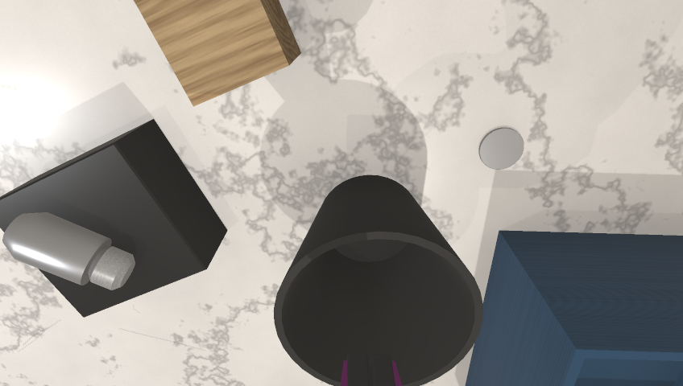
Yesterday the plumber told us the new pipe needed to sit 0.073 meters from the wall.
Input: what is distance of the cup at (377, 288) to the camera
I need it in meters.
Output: Roughly 0.212 meters from the viewpoint.
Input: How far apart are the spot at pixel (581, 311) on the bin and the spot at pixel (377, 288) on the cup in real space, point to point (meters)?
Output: Approximately 0.092 meters.
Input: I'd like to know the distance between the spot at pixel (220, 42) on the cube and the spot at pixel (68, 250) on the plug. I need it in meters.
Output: ~0.106 meters
